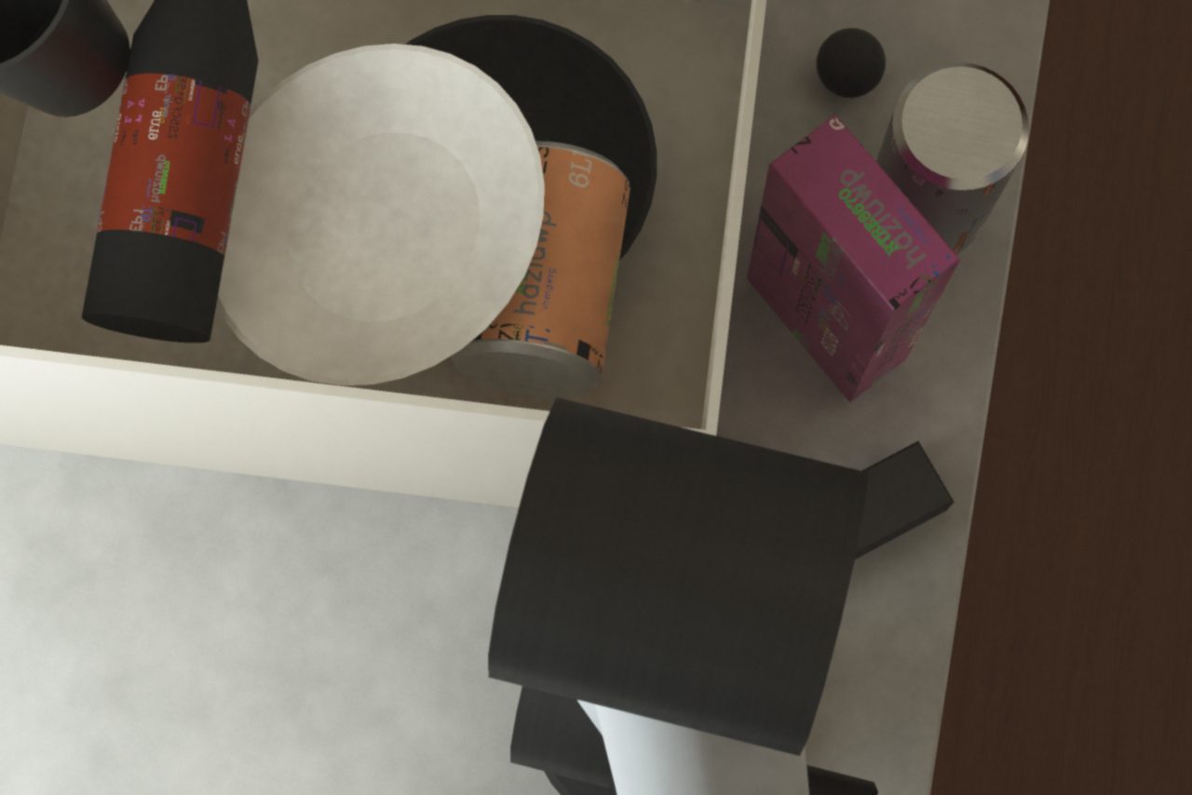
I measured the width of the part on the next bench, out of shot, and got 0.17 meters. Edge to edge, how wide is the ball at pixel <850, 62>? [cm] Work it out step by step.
Depth ≈ 105.6 cm
Opposite edges: (816, 62), (885, 62)
Apparent size = 885 − 816 = 69 px
Focal length ≈ 1960 px
Real size = depth × apparent size ÷ focal length = 105.6 × 69 ÷ 1960 = 3.7 cm
